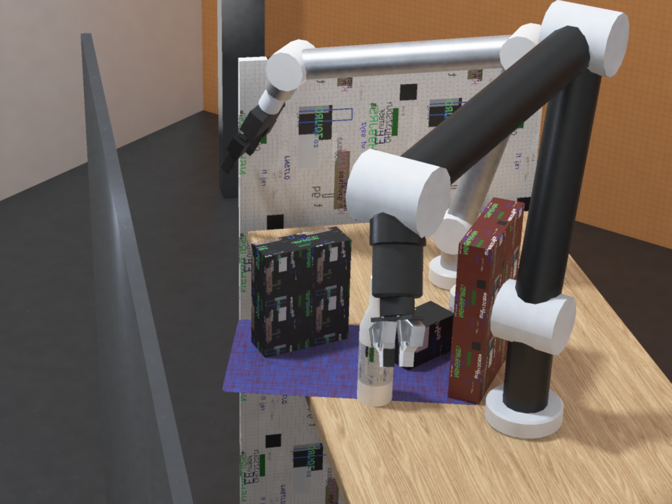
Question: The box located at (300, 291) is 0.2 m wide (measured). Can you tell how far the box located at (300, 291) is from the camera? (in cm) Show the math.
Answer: True size = 20.0 cm (your figure)
Edges: (251, 292), (349, 292)
Apparent size = 349 - 251 = 98 px
Focal length ≈ 1450 px
Depth = focal length · true size / apparent size = 1450 · 20.0 / 98 = 295.9 cm
